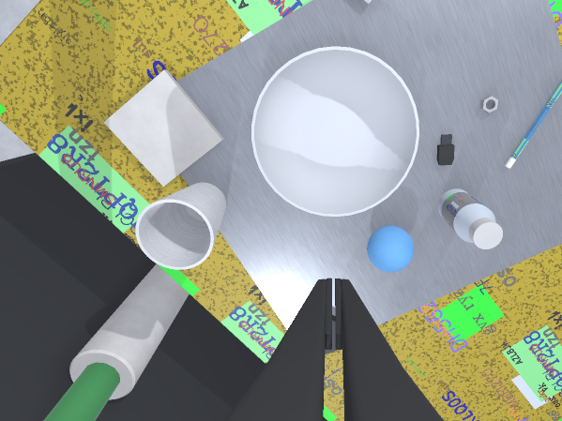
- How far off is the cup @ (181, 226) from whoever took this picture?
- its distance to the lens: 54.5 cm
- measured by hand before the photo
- 54.5 cm.
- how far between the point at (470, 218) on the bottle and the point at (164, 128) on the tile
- 42.2 cm.
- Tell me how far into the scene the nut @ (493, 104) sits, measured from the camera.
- 47.8 cm.
